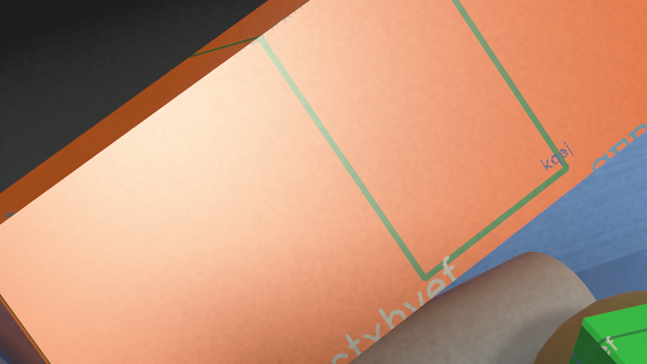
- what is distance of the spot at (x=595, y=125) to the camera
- The spot at (x=595, y=125) has a depth from the camera of 23.4 inches.
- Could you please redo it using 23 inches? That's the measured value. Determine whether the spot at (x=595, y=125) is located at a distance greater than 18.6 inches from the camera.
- Yes.
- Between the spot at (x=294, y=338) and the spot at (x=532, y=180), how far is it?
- The straight-line distance between the spot at (x=532, y=180) and the spot at (x=294, y=338) is 3 inches.
